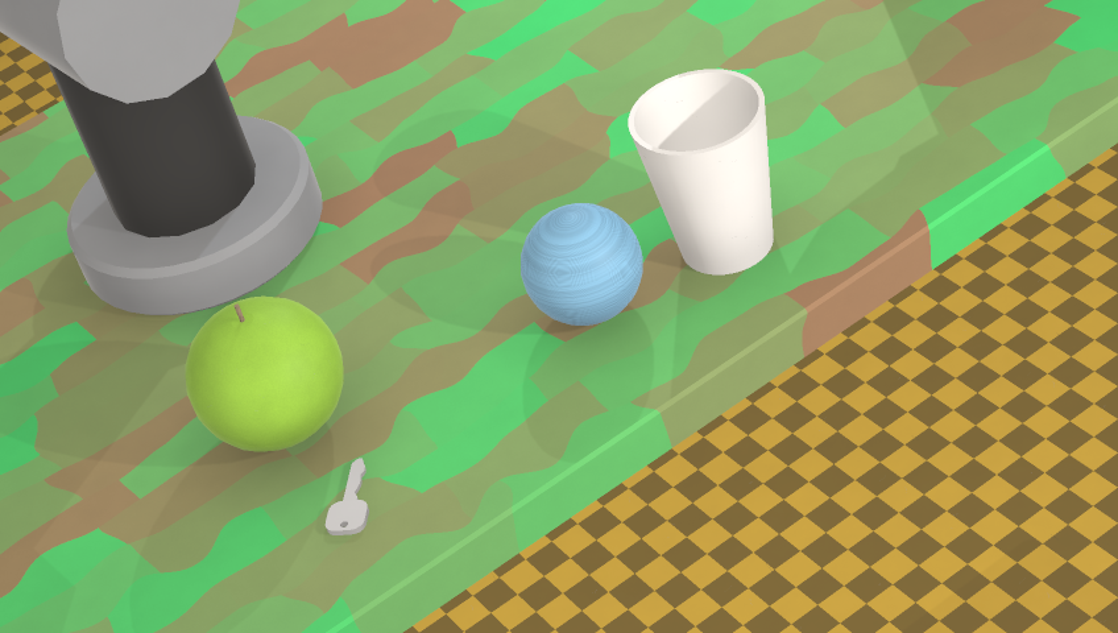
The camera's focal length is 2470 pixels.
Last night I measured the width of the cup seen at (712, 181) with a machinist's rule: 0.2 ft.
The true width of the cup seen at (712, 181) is 0.2 ft.
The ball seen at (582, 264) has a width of 0.2 ft.
